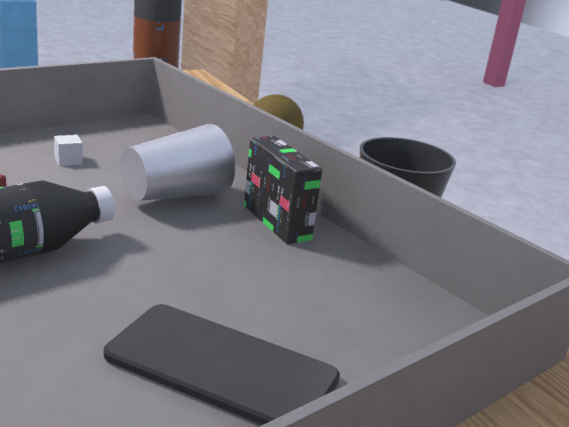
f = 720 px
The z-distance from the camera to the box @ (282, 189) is 0.64 m.
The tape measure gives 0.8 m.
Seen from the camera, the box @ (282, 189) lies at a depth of 0.8 m.
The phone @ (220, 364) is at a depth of 0.587 m.
